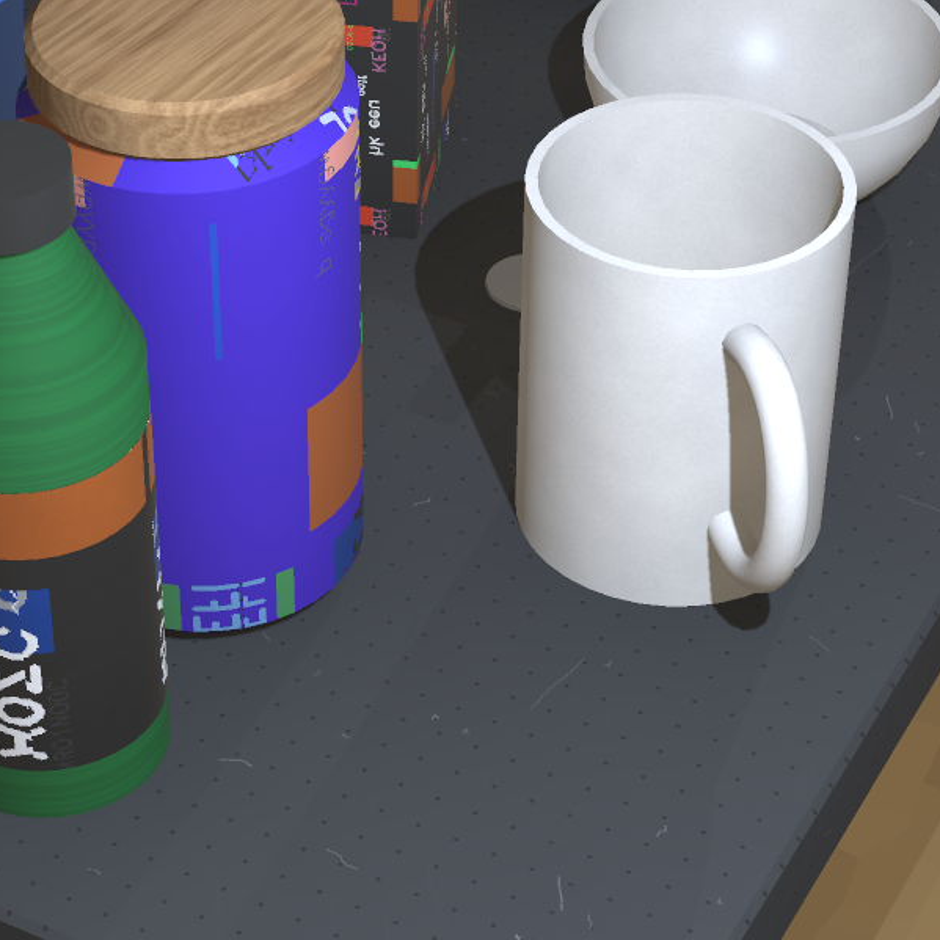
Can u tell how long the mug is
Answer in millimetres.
About 124 mm.
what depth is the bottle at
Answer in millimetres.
About 653 mm.
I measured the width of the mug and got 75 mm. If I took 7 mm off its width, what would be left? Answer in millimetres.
68 mm.
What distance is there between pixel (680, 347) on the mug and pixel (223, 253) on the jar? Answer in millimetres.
About 110 mm.
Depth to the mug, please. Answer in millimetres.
About 715 mm.
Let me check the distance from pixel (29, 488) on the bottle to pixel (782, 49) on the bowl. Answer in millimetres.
About 364 mm.
